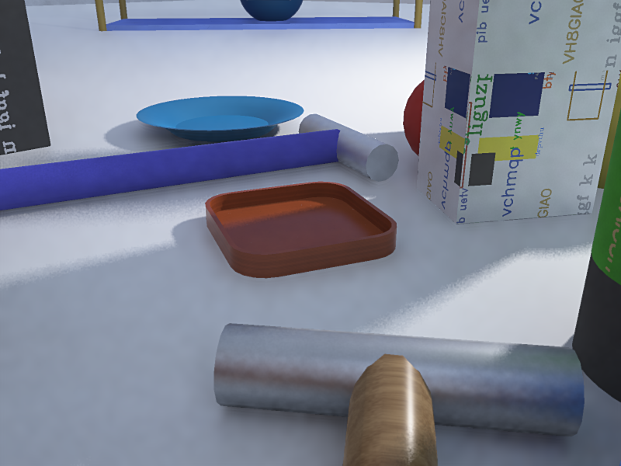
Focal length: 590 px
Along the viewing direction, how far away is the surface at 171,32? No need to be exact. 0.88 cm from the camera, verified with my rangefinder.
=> 0.88 cm can't be right. It looks like about 156 cm.
